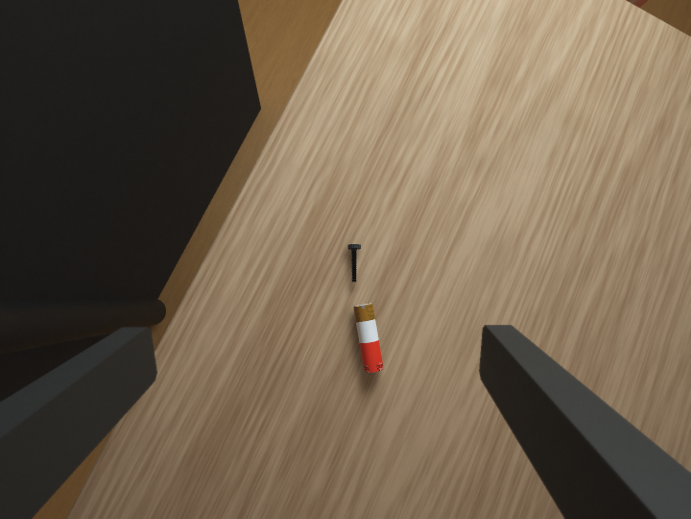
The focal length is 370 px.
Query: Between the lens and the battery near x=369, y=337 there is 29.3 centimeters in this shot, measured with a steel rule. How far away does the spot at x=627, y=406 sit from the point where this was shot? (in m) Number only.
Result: 0.329
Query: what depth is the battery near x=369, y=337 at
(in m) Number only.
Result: 0.293
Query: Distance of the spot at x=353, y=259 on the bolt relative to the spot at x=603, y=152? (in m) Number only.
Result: 0.261
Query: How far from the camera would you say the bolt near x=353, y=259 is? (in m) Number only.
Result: 0.307
